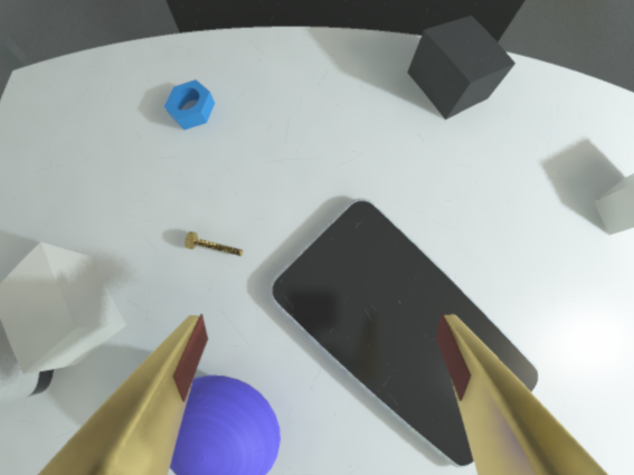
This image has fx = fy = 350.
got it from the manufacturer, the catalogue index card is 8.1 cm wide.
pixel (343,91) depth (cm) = 21
